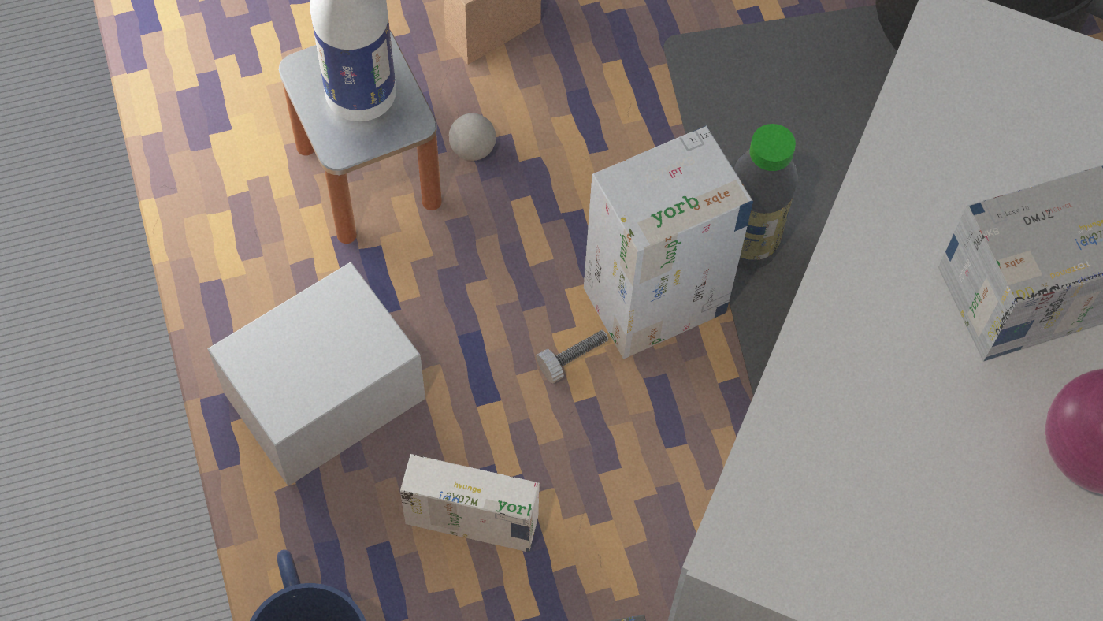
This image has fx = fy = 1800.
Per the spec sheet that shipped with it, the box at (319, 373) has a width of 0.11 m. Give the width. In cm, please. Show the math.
Physical span = 11.0 cm (from the question)
No estimate is needed, so the answer is 11.0 cm.
